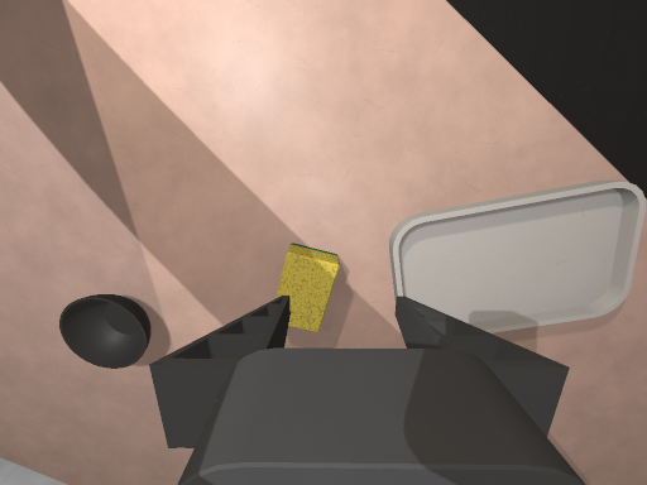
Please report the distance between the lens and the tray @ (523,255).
Looks like 331 mm.
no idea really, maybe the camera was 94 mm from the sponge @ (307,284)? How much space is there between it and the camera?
The depth is 307 mm.
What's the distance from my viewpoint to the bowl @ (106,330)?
It's roughly 364 mm from the lens.
